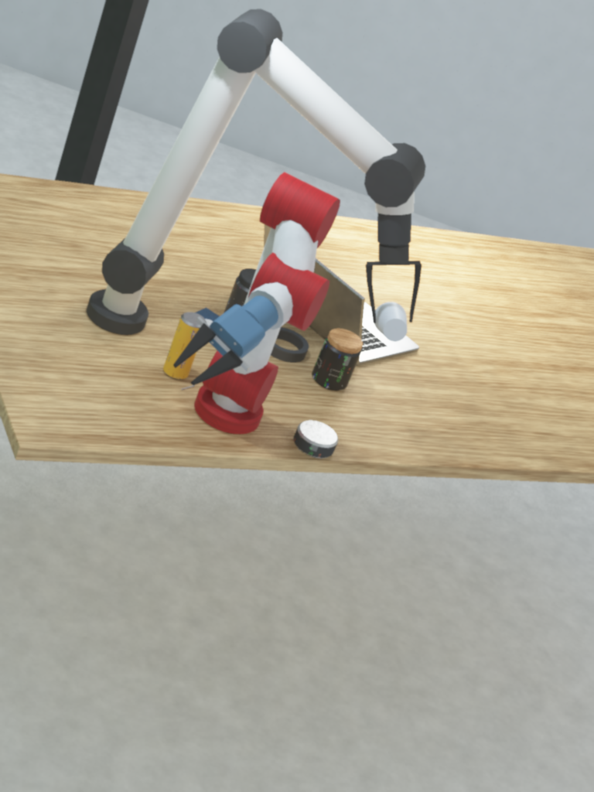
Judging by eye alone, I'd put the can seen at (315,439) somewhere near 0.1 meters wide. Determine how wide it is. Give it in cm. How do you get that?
Depth ≈ 316.6 cm
Endpoints: (295, 431), (335, 447)
Size in the image = √((335 - 295)² + (447 - 431)²) = 43 px
Focal length ≈ 1620 px
Physical size = depth · size in the image / focal length = 316.6 · 43 / 1620 = 8.4 cm
